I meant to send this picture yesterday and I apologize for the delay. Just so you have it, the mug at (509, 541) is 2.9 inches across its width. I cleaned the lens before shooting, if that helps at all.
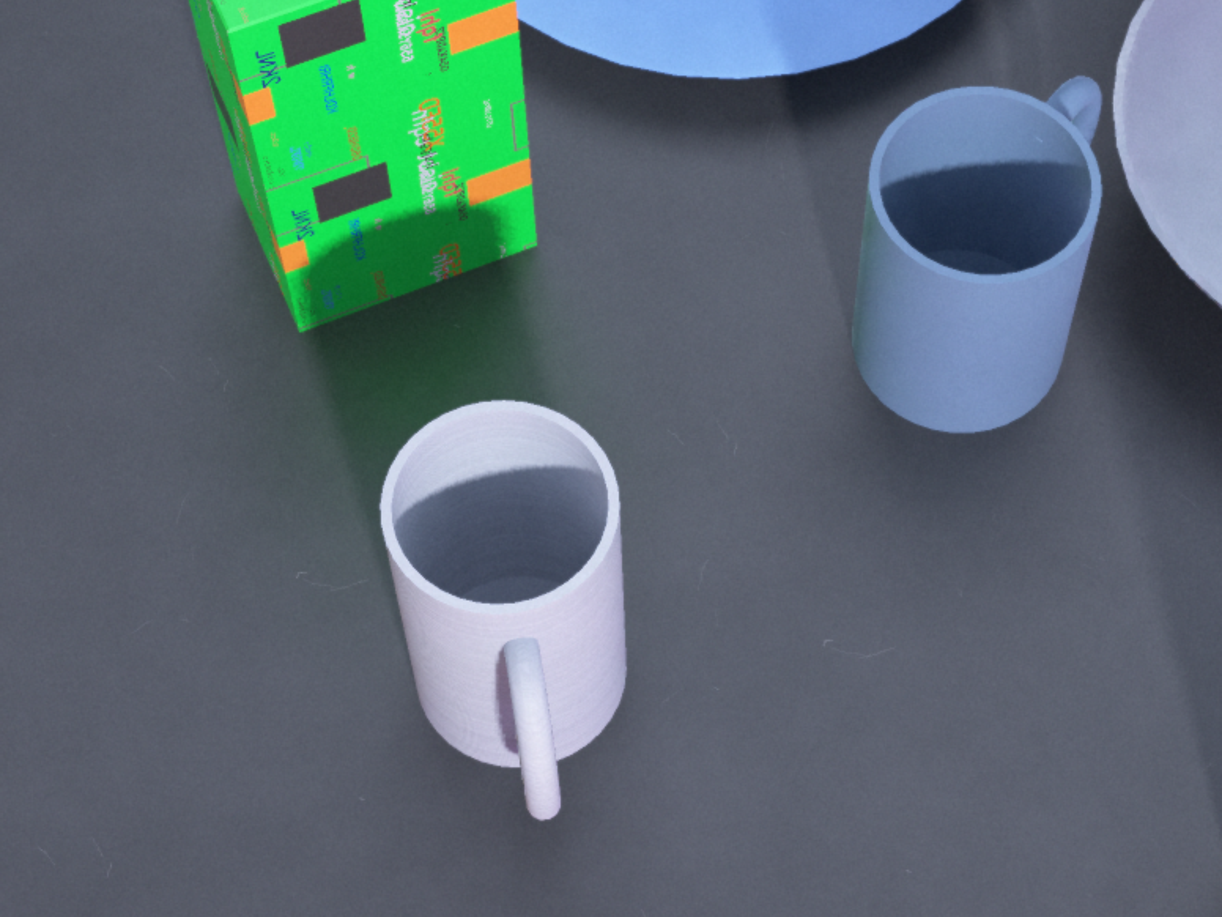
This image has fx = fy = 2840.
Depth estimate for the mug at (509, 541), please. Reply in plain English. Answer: The range from the camera to the mug at (509, 541) is 40 inches.
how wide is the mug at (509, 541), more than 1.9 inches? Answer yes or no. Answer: yes
